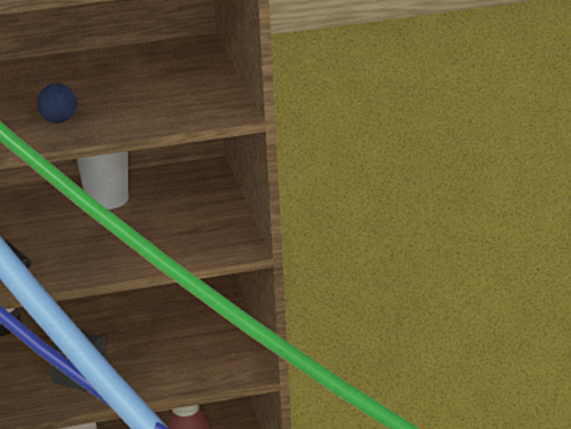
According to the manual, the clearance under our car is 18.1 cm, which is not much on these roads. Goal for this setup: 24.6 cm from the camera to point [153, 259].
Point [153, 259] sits 30.9 cm from the camera.
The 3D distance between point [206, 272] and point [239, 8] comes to 27.2 cm.
